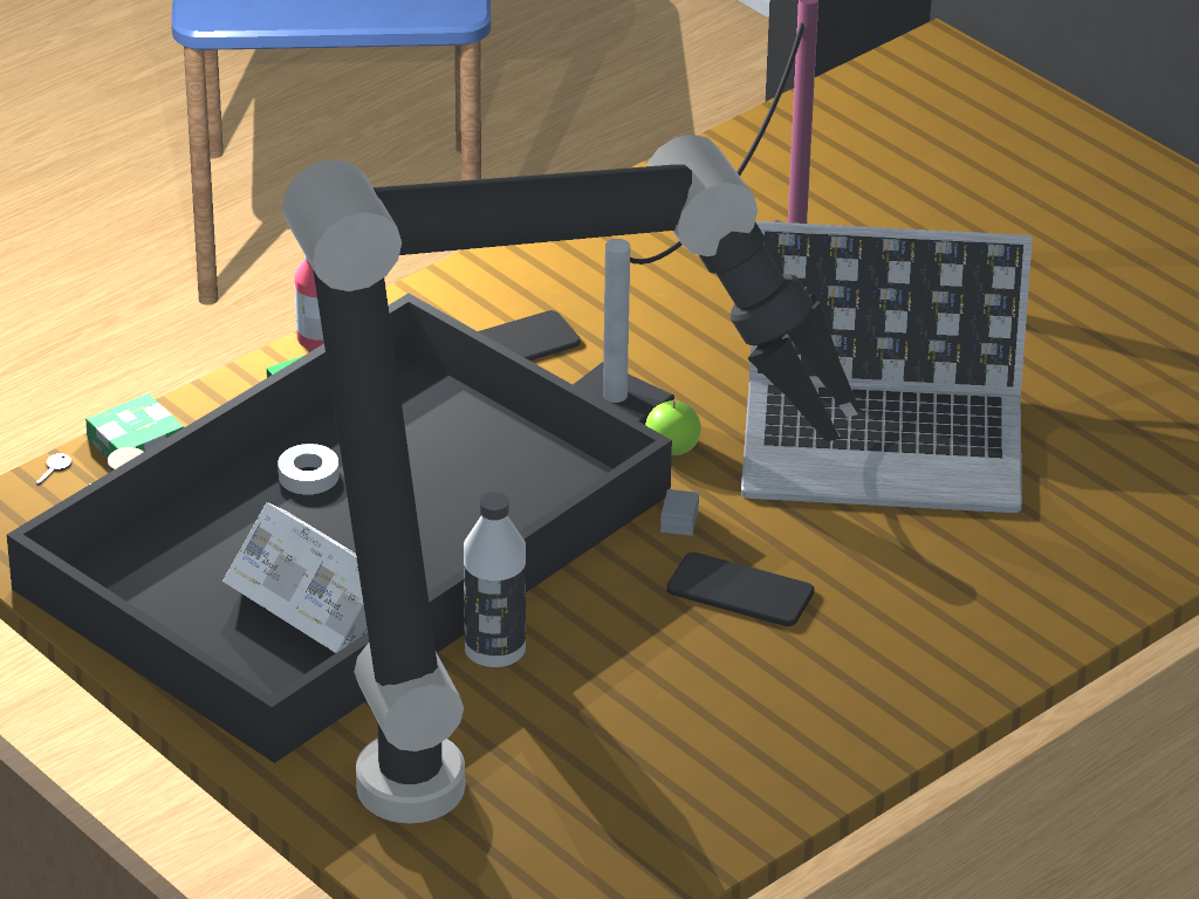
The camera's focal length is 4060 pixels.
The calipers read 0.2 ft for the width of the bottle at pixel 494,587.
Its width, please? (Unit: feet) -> 0.2 ft wide.
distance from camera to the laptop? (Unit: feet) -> It's 14.7 ft away.
